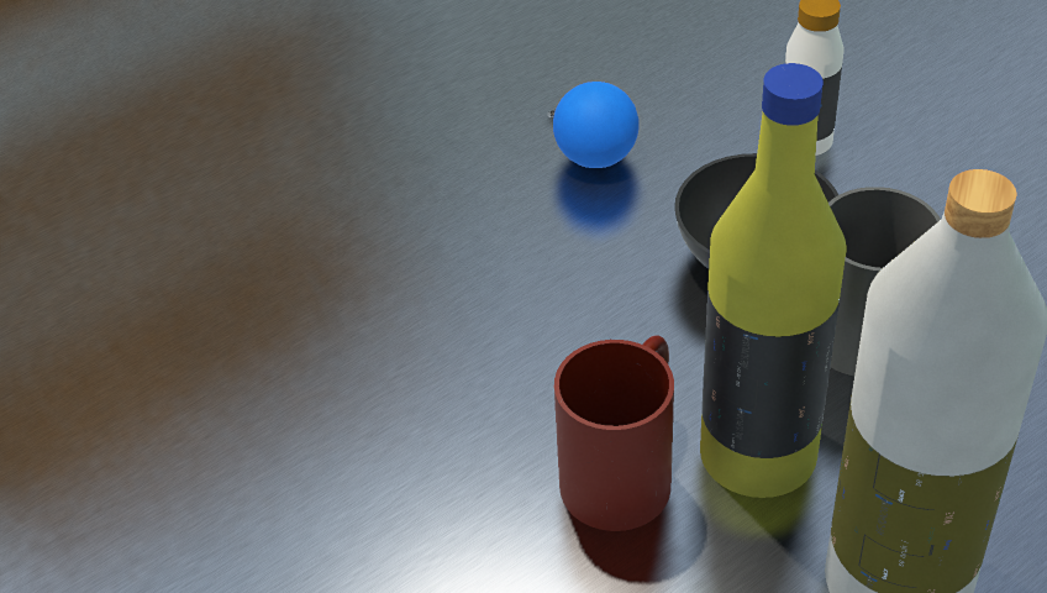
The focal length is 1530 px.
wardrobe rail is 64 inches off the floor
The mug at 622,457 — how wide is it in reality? 2.7 inches.
